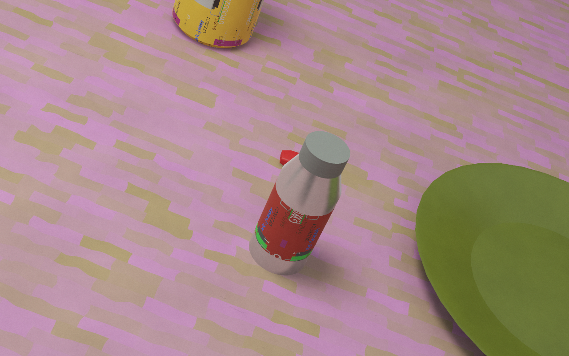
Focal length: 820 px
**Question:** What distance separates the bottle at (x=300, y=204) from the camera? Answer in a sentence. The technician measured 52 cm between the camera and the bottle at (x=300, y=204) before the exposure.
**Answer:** It's 52 cm away.

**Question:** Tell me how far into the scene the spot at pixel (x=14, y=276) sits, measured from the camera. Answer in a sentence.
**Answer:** The camera is 49.2 cm from the spot at pixel (x=14, y=276).

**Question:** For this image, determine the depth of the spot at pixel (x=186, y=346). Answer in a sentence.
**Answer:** It's 49.5 cm away.

